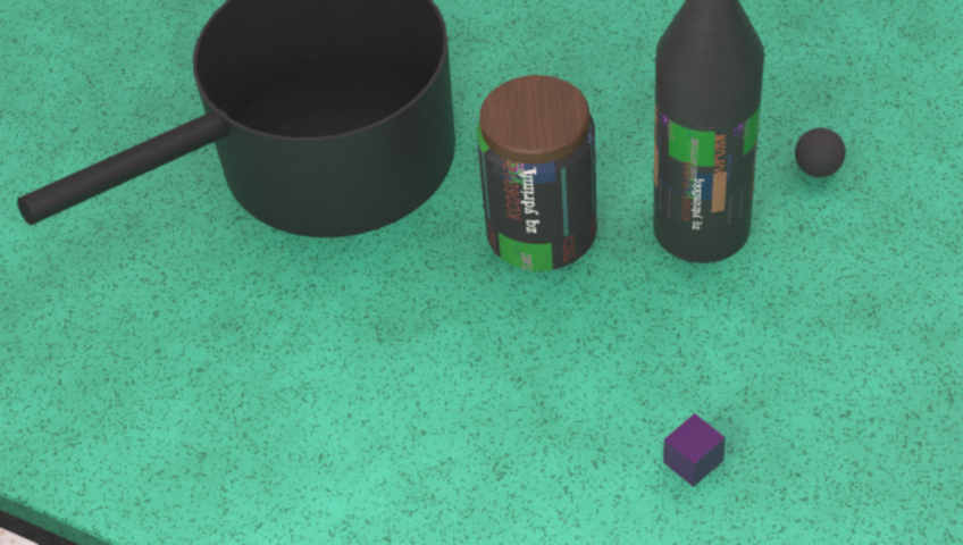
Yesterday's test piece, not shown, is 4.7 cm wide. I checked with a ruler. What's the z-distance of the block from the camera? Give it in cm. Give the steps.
Actual span ≈ 4.1 cm
Opposite edges: (673, 470), (714, 429)
Span in the image = √((714 − 673)² + (470 − 429)²) = 58 px
Focal length ≈ 1730 px
Distance from the camera = focal length × actual span / span in the image = 1730 × 4.1 / 58 = 122.3 cm
